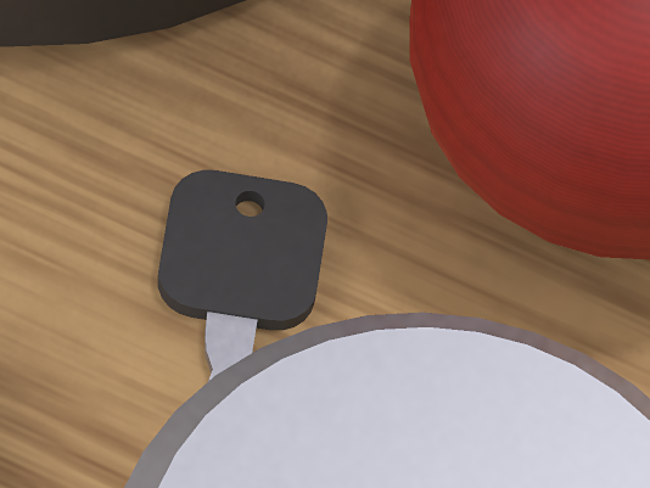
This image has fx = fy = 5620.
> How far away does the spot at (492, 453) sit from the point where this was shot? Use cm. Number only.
62.7
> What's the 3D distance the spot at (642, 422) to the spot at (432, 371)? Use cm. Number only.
2.4
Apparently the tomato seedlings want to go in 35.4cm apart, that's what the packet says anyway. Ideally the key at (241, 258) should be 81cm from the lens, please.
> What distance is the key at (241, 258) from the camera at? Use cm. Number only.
75.9
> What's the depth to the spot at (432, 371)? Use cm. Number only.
63.2
